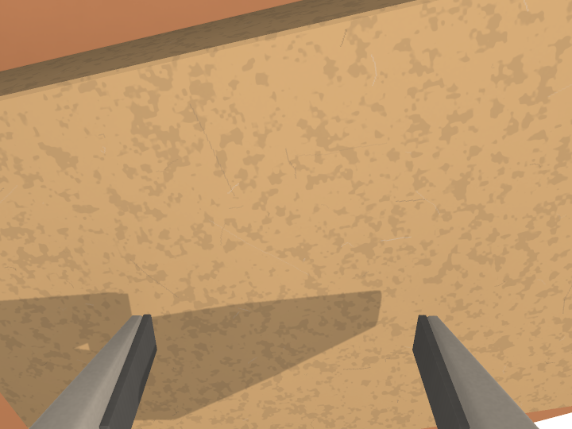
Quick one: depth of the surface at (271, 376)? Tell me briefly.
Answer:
About 14.7 cm from the camera.
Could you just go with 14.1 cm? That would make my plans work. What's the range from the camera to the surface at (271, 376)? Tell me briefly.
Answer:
14.7 cm.
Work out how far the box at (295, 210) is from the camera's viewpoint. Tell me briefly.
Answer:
11.7 cm from the camera.
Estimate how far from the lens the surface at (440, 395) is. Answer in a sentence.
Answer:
It's 10.1 cm away.
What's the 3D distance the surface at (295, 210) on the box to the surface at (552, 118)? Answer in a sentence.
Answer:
I'd say 6.2 cm.
